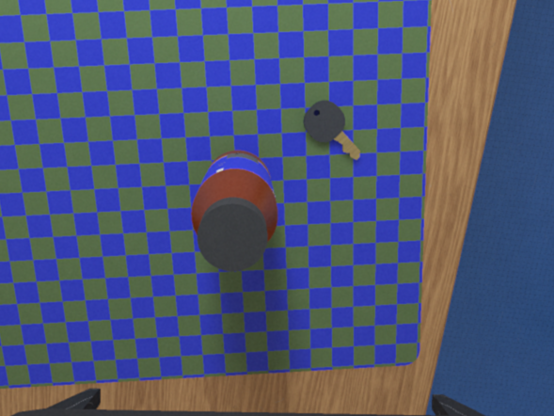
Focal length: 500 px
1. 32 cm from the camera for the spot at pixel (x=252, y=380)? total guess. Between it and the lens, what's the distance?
About 37 cm.
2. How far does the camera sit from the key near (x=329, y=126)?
About 32.5 cm.
